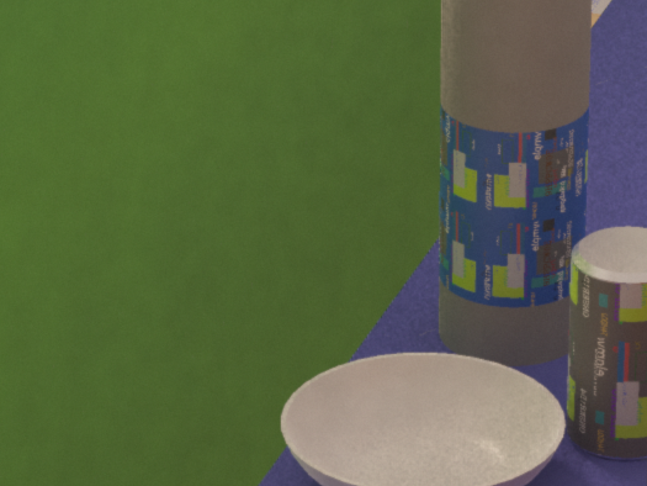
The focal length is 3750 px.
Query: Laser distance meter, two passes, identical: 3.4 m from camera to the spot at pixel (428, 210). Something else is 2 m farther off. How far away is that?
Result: 5.4 m.
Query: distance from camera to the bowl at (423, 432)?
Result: 2.17 m.
